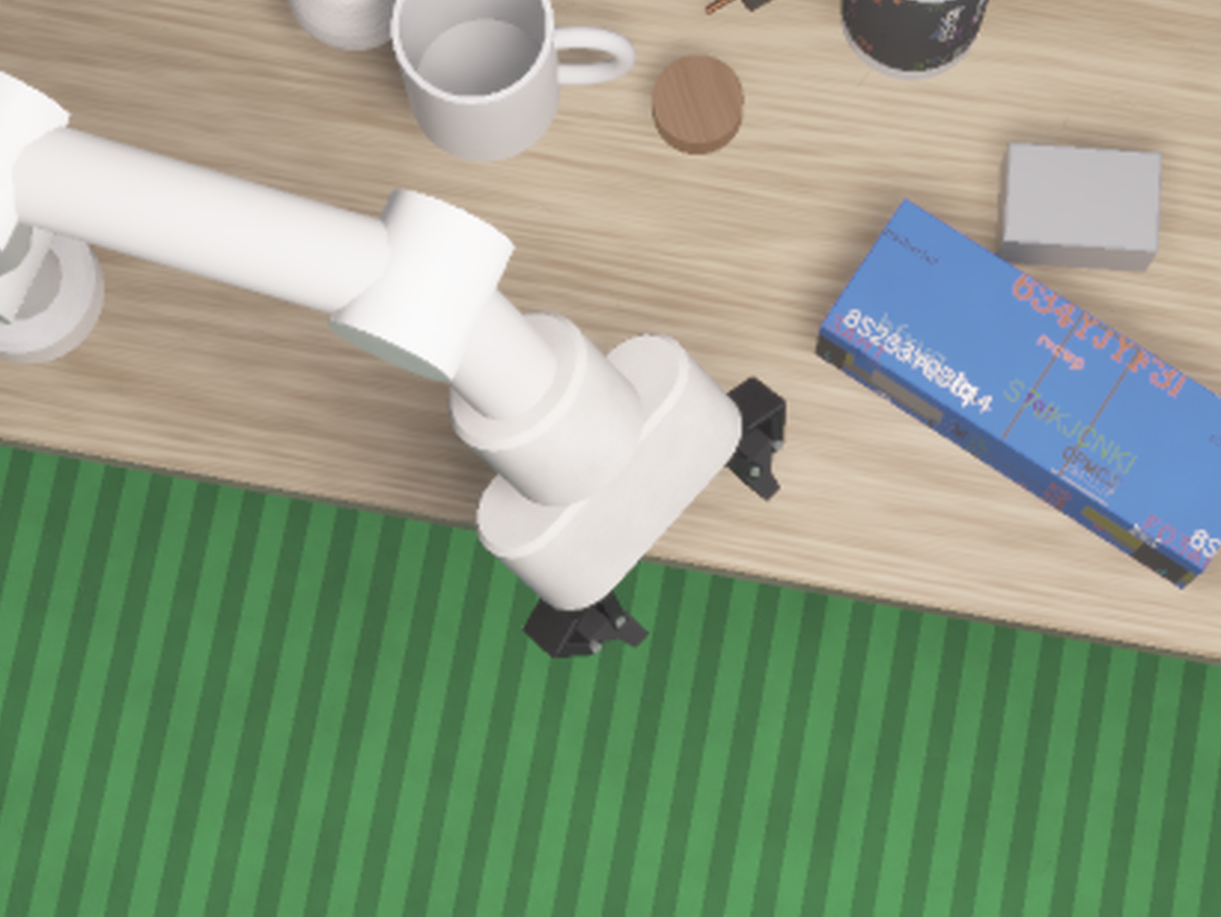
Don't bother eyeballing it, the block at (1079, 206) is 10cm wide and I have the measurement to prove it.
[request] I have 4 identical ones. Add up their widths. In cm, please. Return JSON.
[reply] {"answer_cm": 40}
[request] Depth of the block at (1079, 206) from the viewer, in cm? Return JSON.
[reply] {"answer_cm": 214}
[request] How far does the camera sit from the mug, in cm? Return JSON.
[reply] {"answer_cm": 223}
